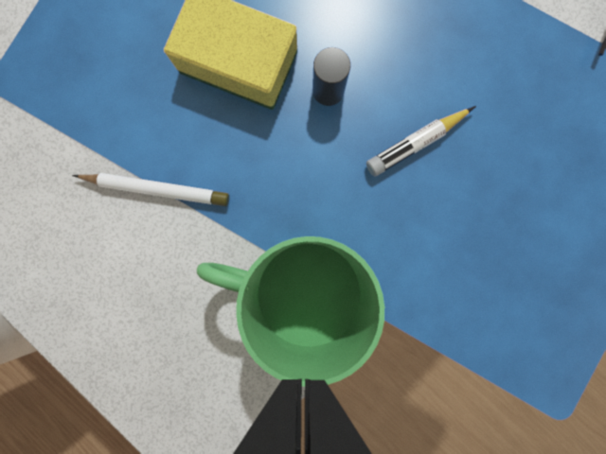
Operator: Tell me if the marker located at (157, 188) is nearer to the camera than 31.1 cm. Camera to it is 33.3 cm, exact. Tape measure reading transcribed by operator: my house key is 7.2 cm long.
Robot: No.
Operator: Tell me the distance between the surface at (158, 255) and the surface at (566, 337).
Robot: Around 37.7 cm.
